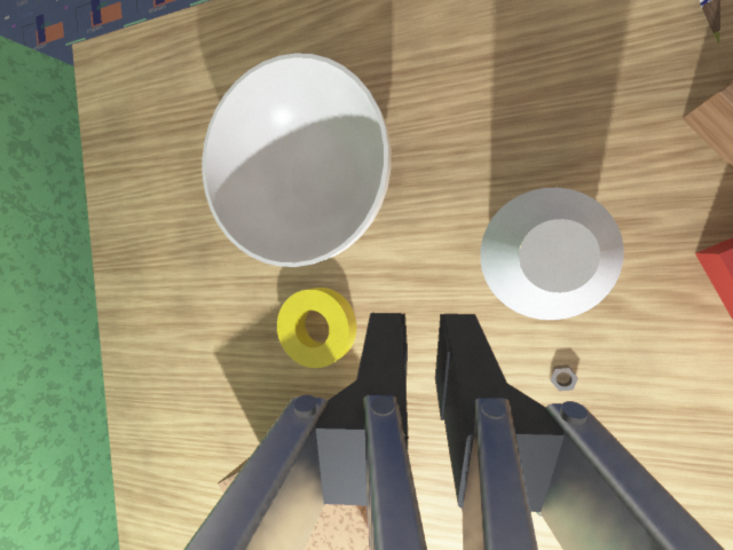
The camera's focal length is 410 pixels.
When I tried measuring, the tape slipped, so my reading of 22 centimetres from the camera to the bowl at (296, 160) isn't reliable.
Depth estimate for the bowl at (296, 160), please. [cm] The camera is 35.5 centimetres from the bowl at (296, 160).
